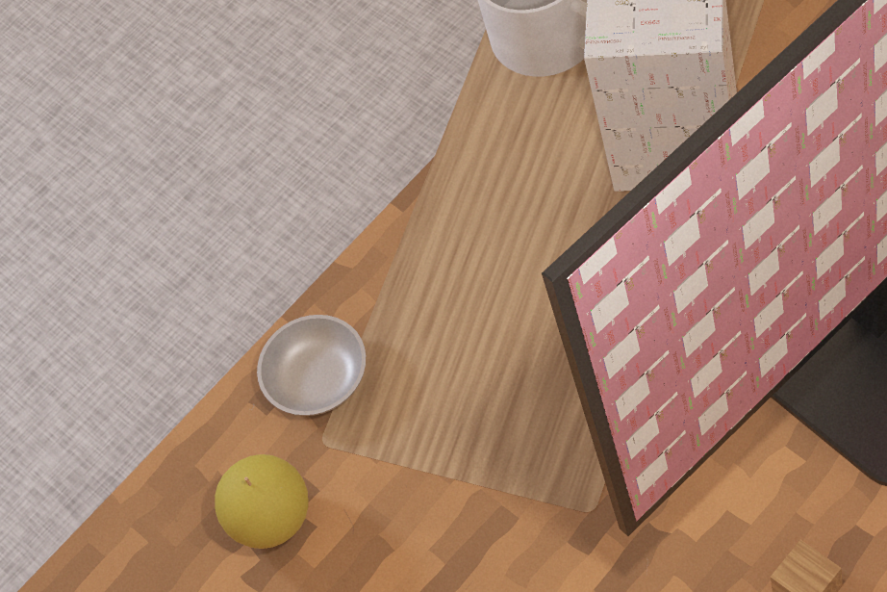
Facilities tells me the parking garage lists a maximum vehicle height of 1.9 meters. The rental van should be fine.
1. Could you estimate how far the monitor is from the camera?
1.24 meters
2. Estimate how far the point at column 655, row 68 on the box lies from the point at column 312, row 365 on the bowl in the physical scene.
0.35 meters
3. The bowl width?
0.08 meters
